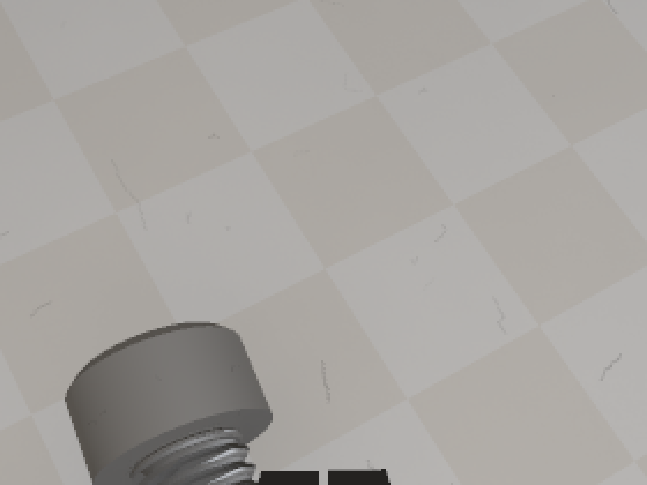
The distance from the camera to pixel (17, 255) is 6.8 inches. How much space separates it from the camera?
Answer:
It's 6.8 inches away.
